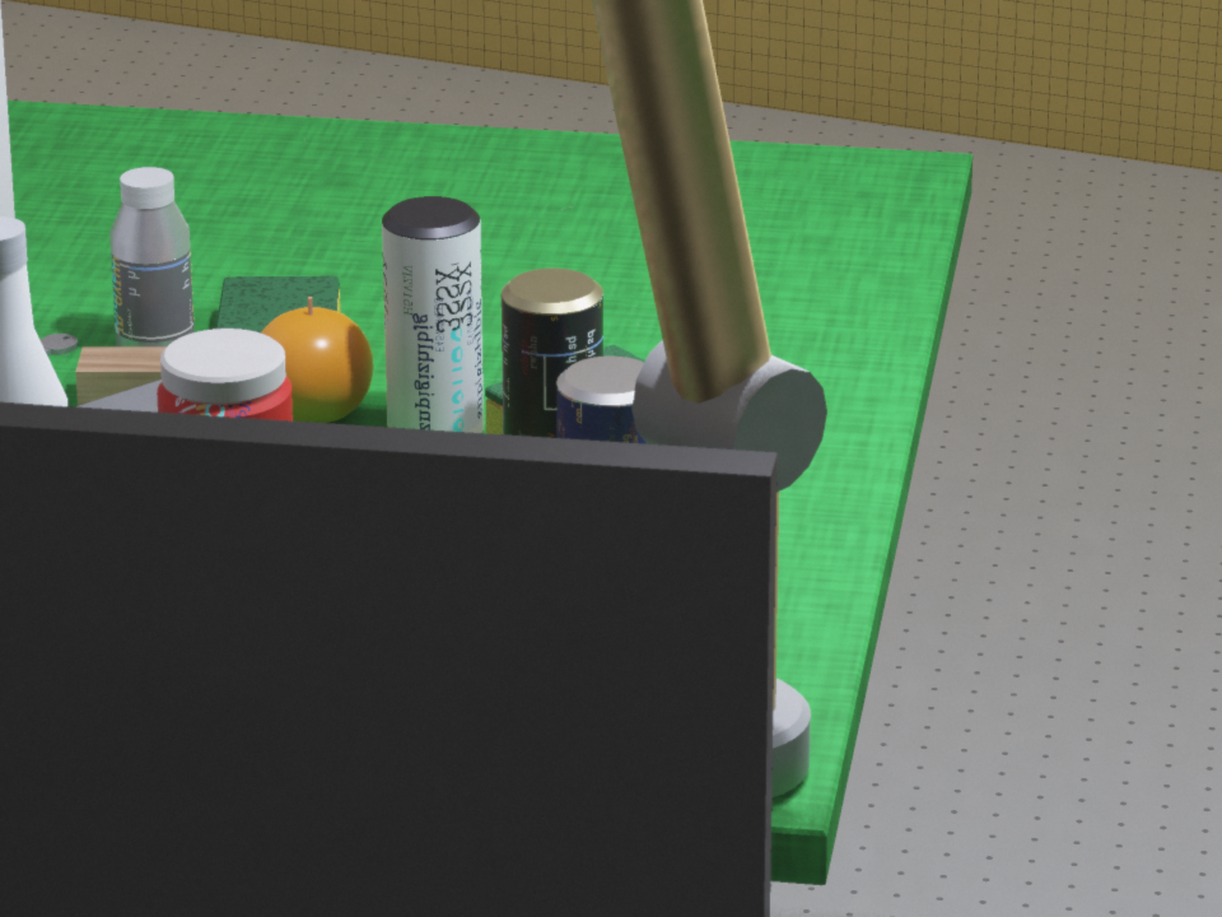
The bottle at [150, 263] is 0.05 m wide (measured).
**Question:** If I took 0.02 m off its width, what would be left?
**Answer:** 0.03 m.

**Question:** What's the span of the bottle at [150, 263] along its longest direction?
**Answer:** 0.11 m.

